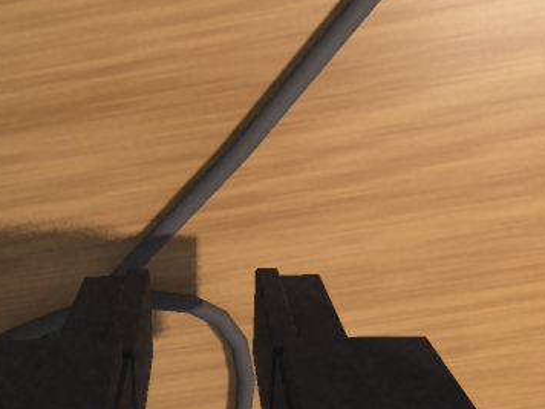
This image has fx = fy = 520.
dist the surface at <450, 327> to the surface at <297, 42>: 104 millimeters
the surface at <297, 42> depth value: 142 millimeters
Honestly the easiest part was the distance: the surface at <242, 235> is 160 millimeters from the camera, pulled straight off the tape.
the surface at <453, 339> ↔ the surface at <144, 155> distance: 117 millimeters
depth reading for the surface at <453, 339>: 181 millimeters
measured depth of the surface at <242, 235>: 160 millimeters
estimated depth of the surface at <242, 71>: 143 millimeters
